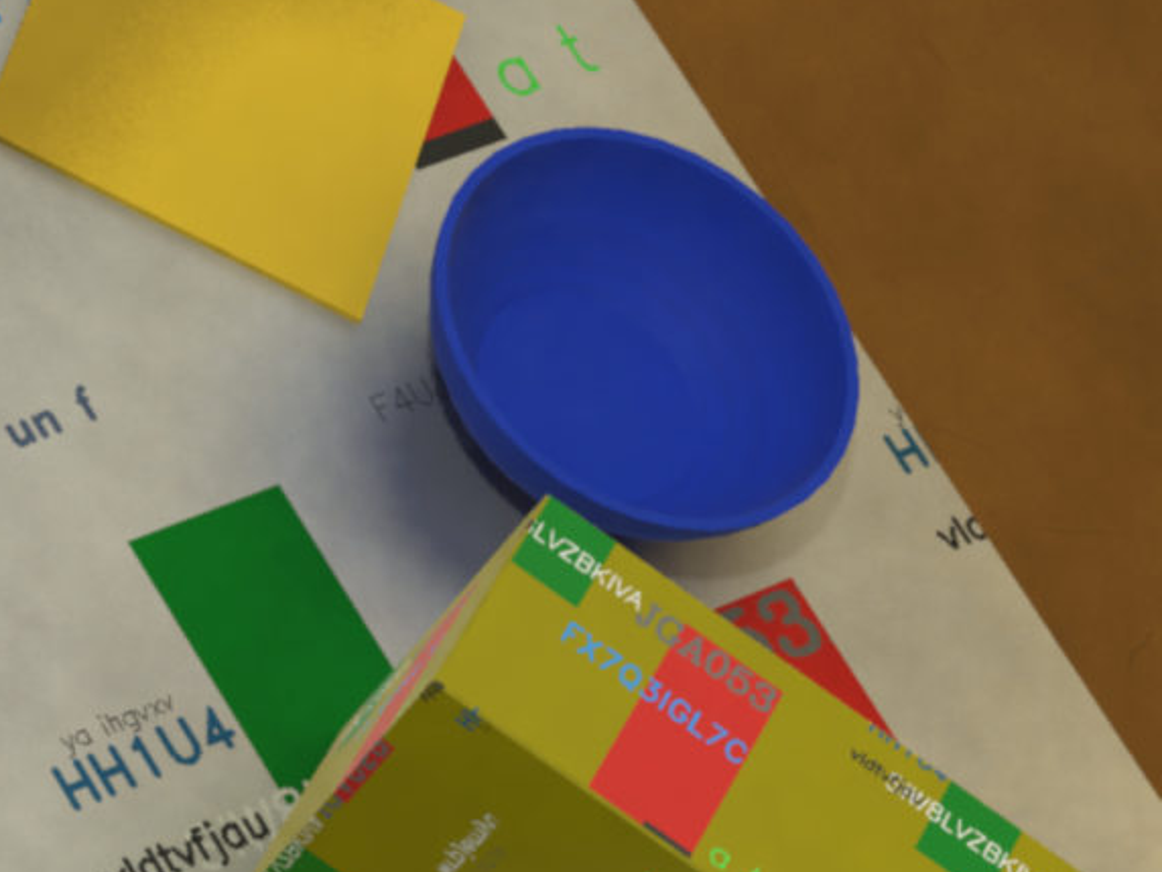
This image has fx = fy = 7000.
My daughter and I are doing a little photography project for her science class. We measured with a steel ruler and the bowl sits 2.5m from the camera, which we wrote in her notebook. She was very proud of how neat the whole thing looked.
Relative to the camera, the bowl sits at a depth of 2.5m.
